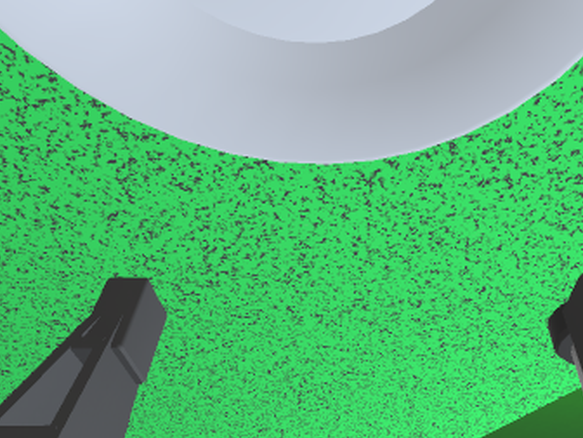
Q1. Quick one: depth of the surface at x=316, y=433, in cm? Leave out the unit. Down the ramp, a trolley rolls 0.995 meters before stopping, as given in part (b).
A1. 58.6

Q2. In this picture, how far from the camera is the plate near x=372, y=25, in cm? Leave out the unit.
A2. 18.6

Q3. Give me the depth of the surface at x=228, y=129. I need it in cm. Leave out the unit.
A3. 22.1

